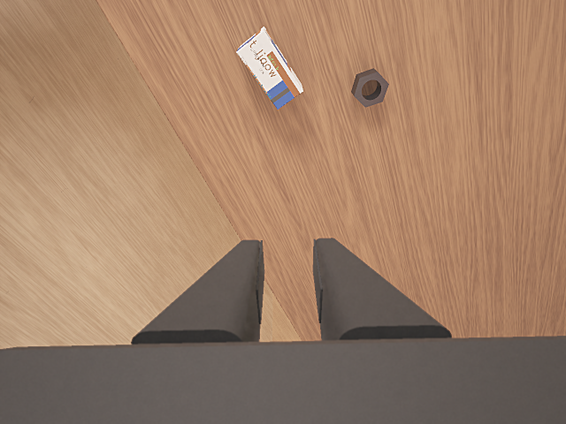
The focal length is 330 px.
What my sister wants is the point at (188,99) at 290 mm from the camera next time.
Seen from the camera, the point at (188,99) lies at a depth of 361 mm.
